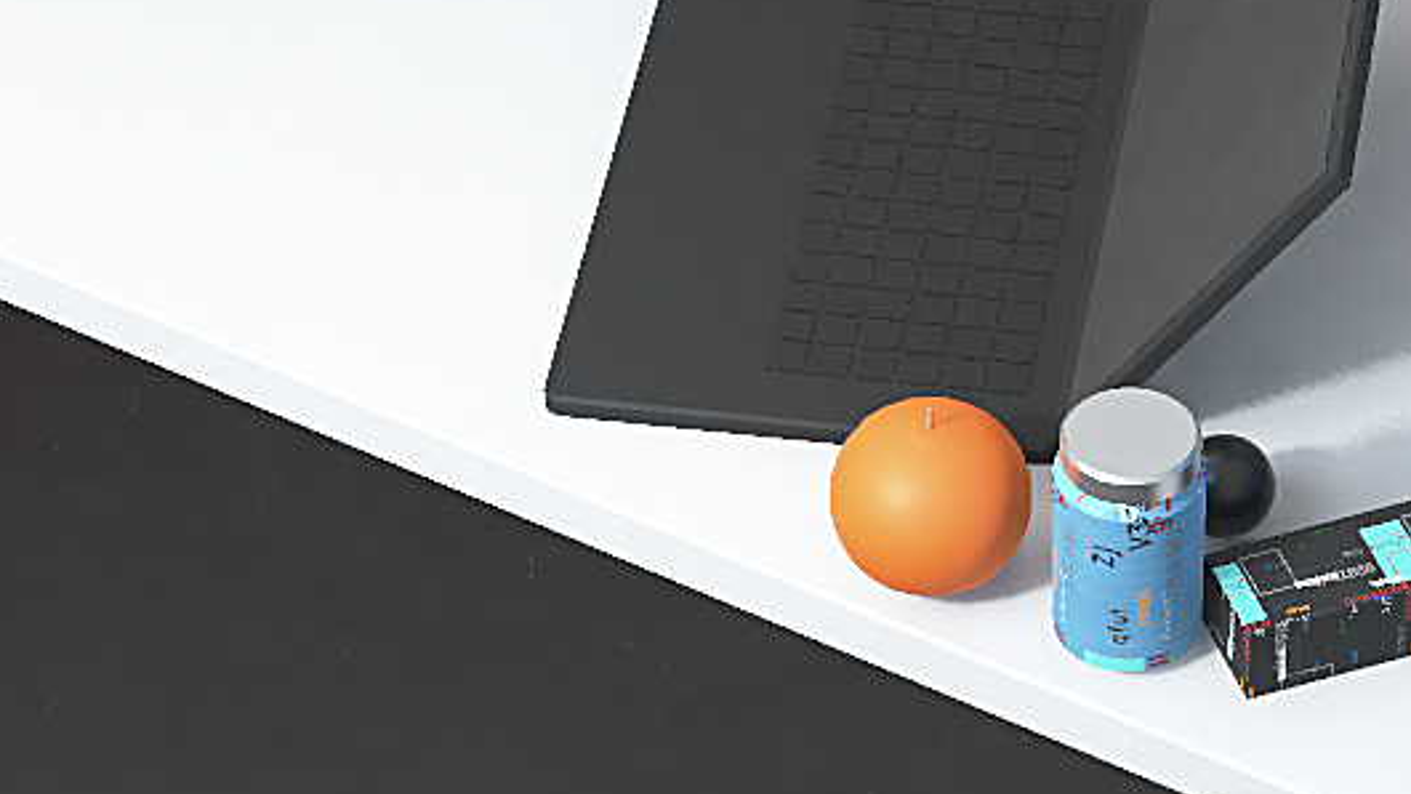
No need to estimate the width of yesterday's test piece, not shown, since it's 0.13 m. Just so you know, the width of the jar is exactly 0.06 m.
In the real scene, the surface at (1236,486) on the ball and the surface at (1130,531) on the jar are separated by 0.1 m, point to point.
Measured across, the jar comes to 0.06 m.
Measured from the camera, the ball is 2.56 m away.
